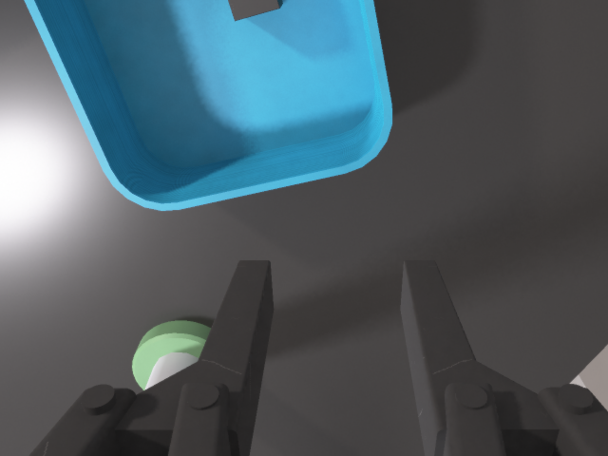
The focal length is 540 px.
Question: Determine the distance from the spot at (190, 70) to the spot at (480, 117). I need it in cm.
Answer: 21.9

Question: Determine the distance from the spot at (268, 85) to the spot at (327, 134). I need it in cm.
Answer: 5.7

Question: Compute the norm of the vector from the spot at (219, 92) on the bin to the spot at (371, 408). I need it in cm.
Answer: 34.8

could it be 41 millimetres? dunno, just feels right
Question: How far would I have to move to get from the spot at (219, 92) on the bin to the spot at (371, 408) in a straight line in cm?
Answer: 34.8

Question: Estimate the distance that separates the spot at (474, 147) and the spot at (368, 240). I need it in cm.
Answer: 11.7

